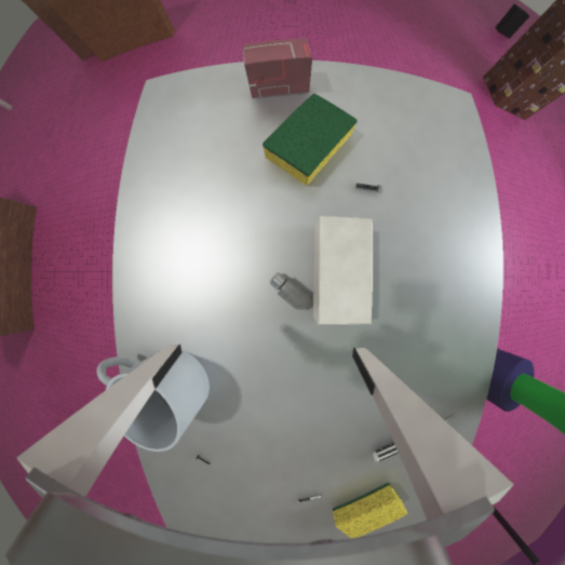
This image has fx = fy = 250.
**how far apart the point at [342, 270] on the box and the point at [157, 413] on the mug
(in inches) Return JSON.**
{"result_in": 10.6}

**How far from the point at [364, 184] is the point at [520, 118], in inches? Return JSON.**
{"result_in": 72.8}

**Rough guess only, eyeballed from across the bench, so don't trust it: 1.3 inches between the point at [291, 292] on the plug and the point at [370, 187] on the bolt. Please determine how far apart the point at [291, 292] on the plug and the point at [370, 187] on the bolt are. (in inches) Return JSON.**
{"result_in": 5.9}

